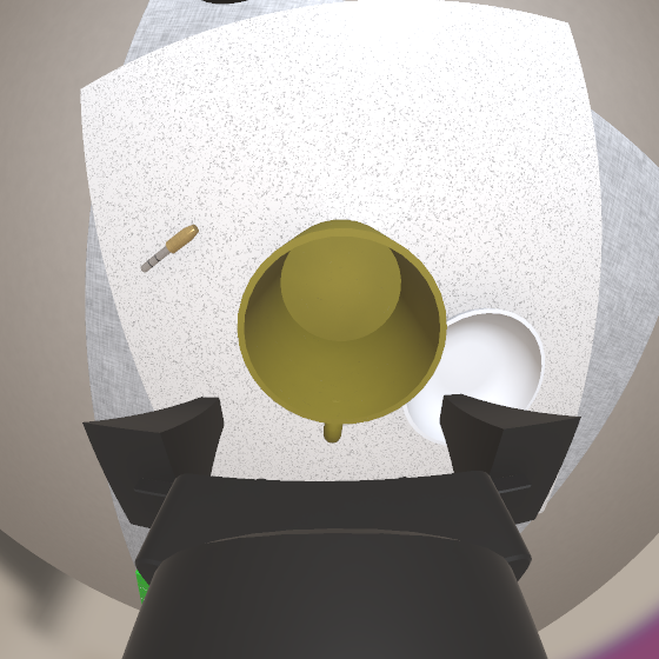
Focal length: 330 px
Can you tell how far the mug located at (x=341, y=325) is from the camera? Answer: roughly 22.9 centimeters
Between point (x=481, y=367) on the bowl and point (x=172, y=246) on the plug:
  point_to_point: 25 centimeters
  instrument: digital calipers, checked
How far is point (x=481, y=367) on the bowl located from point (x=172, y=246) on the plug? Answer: 25 centimeters
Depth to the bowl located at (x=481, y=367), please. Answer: roughly 24.4 centimeters
